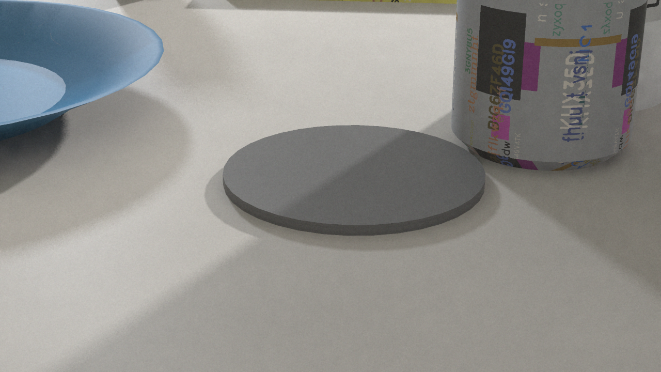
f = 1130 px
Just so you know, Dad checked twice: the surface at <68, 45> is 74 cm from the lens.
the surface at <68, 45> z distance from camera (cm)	74
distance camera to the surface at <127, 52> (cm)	70
